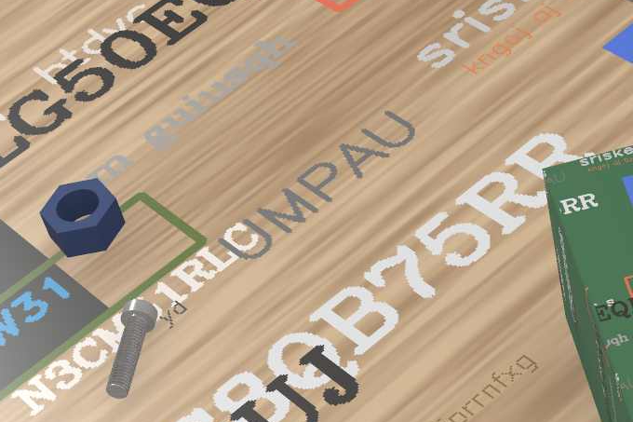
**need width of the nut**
around 2.8 cm

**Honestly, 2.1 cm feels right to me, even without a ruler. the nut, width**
around 2.8 cm

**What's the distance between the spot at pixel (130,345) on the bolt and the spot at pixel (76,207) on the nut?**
around 8.2 cm

